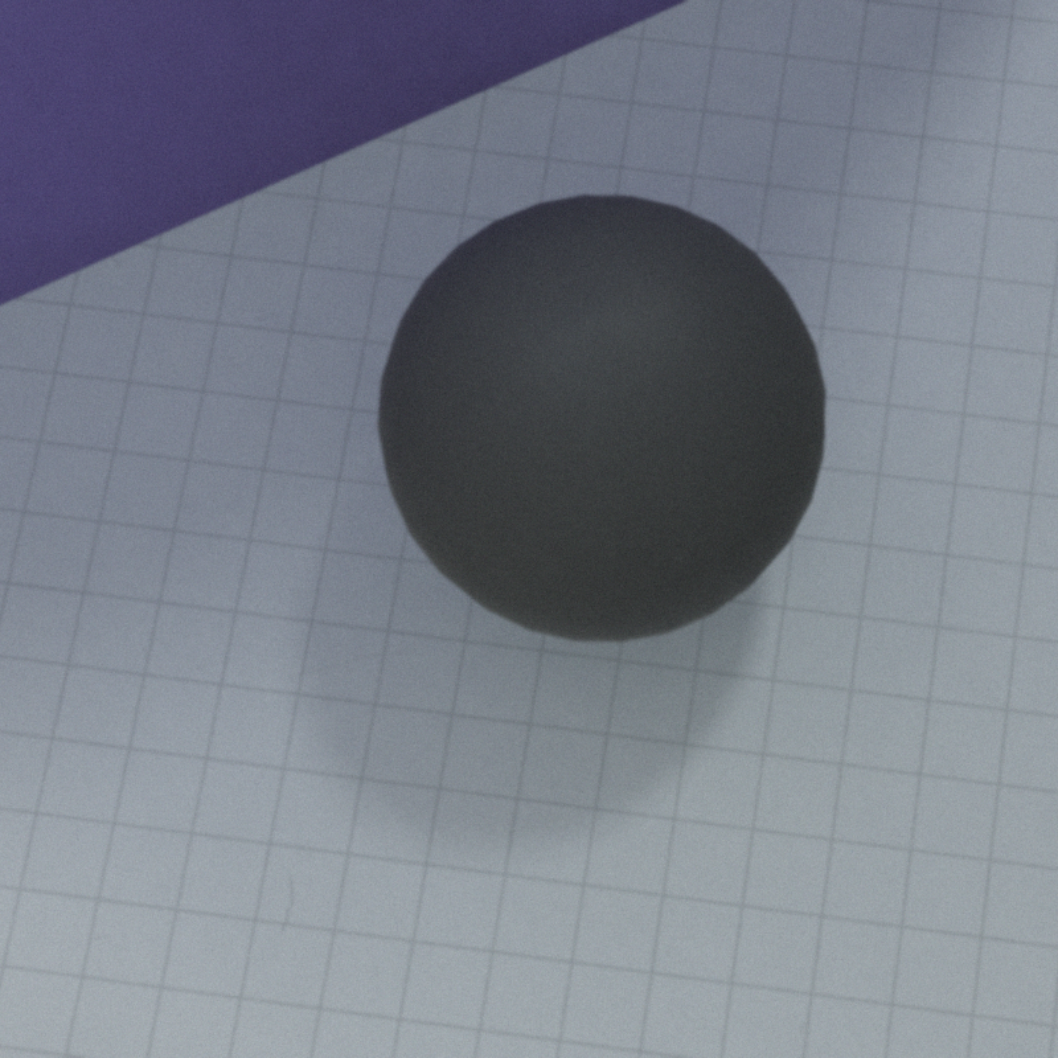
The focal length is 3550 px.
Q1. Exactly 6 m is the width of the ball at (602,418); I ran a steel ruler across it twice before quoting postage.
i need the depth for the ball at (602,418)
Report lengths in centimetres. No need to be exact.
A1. 50 cm

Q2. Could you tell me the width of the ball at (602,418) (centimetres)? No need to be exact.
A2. I think there's been a mix-up: it looks like 6 cm, not 6 m.

